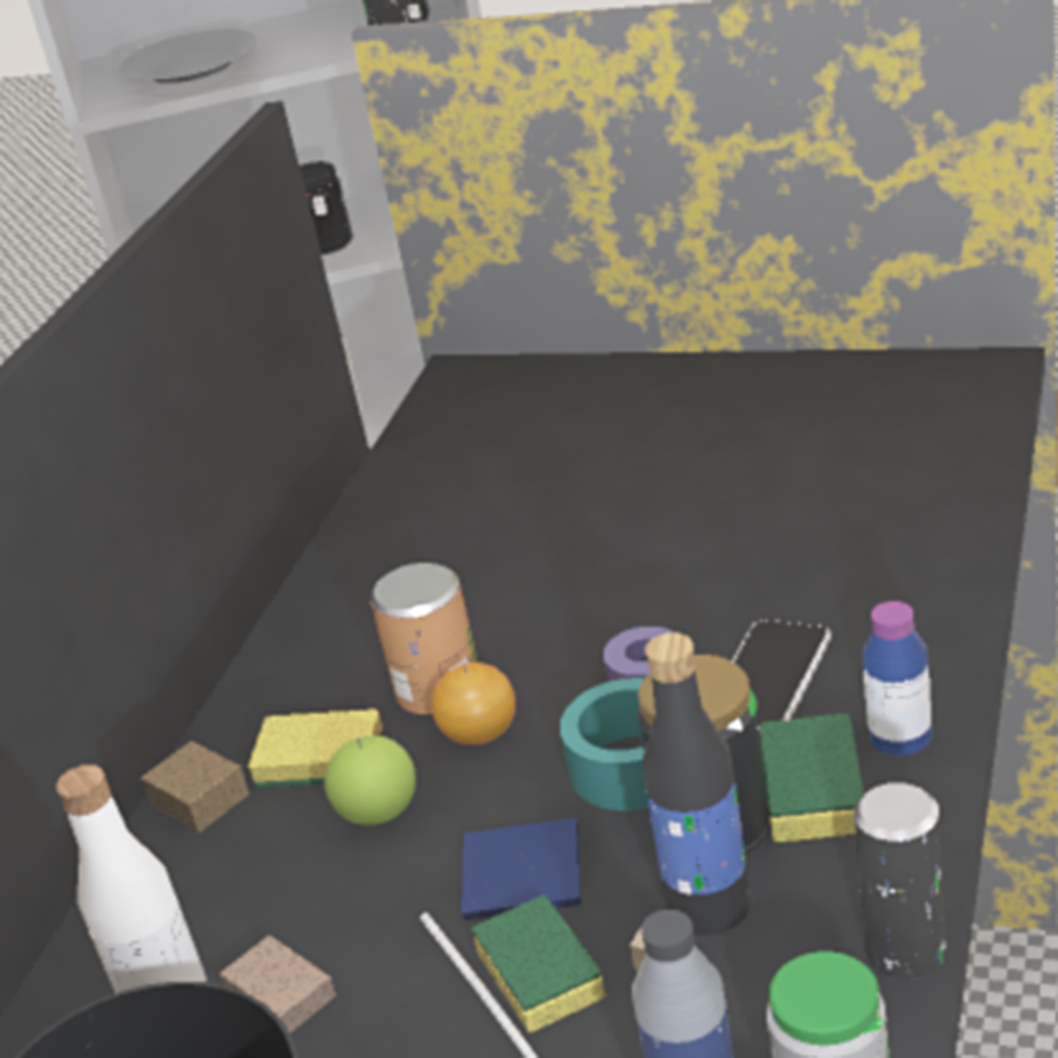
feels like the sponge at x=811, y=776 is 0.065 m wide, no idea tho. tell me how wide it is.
0.066 m.
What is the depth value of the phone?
1.537 m.
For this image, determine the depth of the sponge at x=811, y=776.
1.384 m.
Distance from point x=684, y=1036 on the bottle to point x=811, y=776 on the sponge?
0.331 m.
